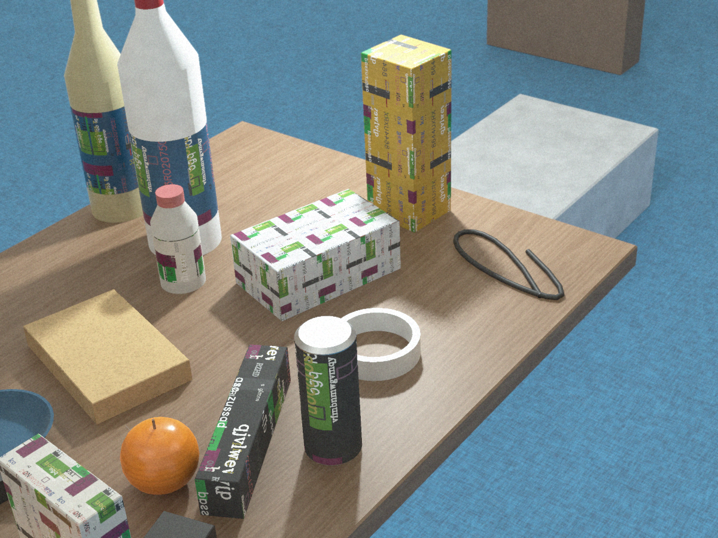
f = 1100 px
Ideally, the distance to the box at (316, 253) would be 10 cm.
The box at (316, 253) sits 117 cm from the camera.
